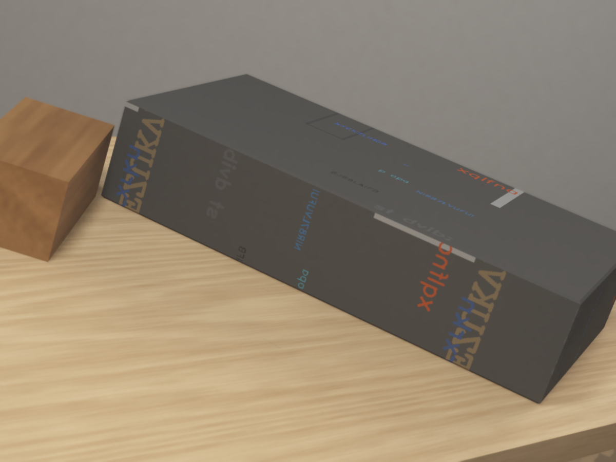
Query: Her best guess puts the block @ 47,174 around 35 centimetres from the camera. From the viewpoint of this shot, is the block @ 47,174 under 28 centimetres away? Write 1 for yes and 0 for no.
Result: 0
